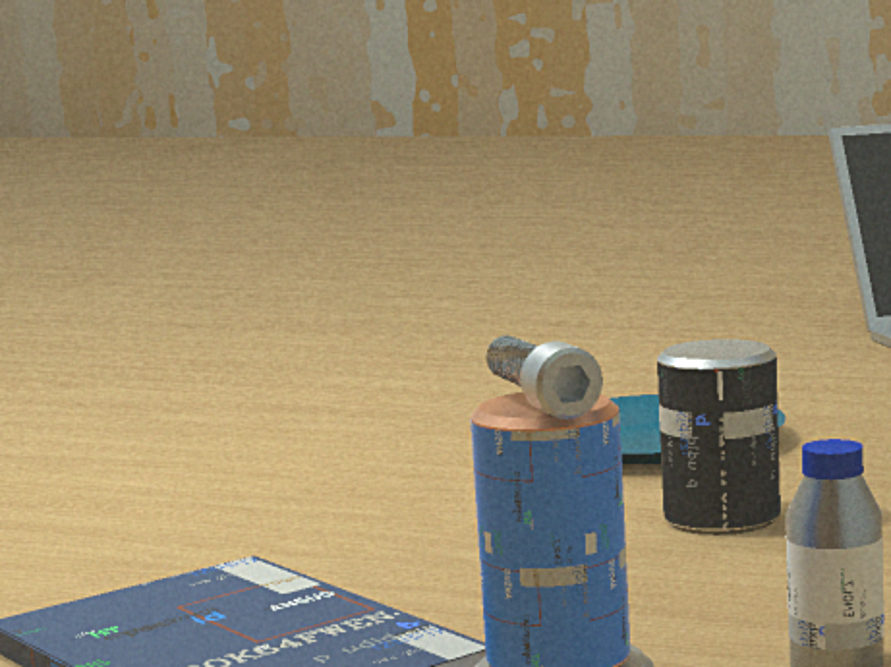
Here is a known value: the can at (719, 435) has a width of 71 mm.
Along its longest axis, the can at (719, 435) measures 119 mm.
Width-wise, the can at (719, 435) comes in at 71 mm.
